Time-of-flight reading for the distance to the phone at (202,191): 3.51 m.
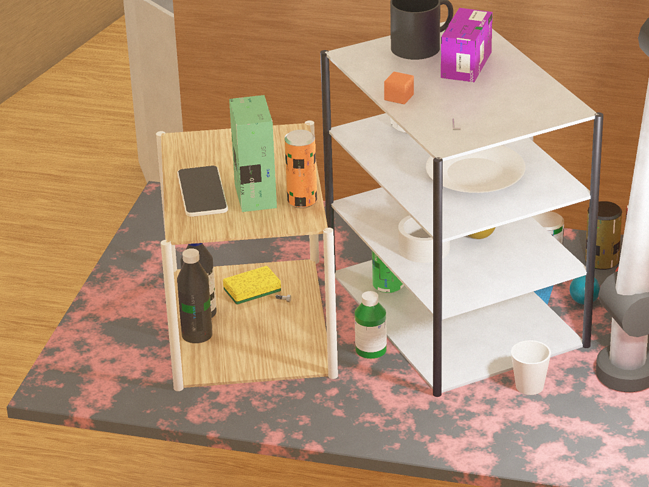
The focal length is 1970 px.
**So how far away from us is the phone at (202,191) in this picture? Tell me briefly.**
Based on your figure, 3.51 m.

